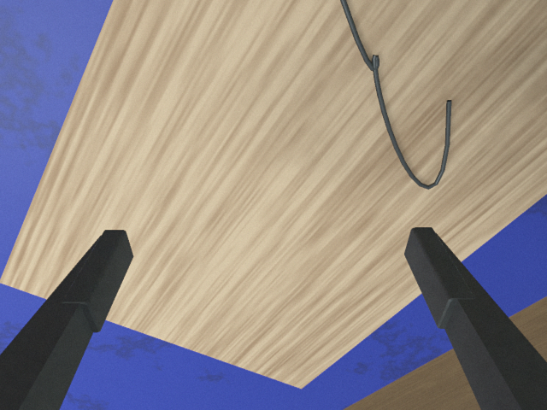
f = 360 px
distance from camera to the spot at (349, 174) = 25 cm
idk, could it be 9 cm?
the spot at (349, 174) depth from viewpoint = 25 cm
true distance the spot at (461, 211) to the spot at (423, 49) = 13 cm
